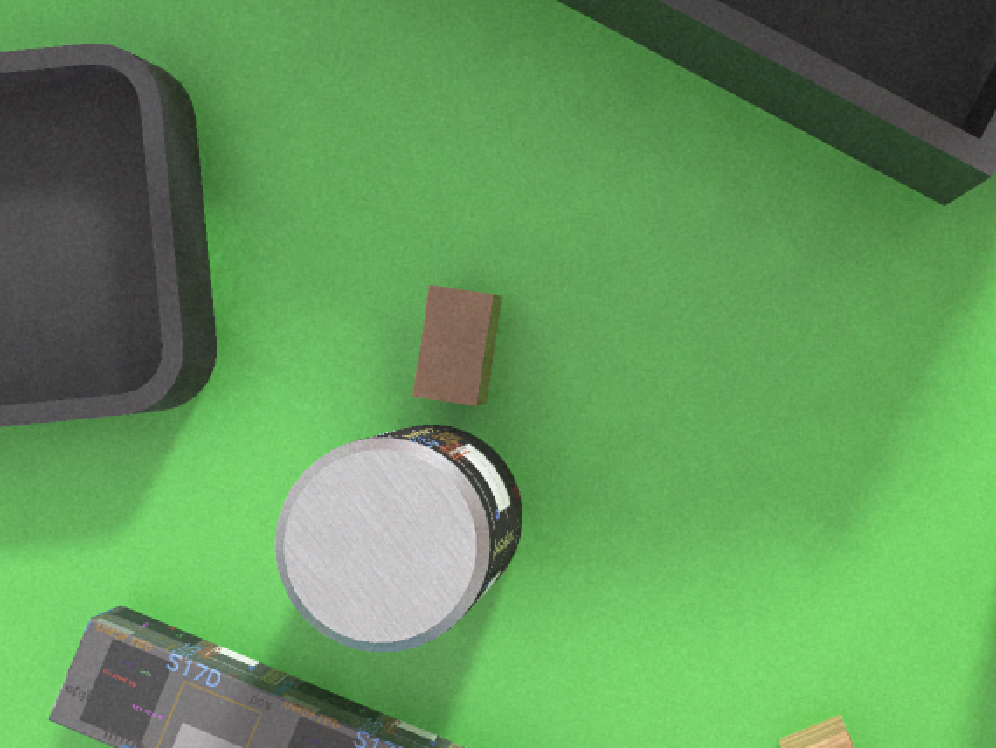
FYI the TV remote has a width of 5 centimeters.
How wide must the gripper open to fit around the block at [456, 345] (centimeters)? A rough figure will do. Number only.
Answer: 3
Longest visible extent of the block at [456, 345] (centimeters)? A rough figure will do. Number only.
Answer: 4
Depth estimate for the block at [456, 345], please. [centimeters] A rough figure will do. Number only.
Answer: 67
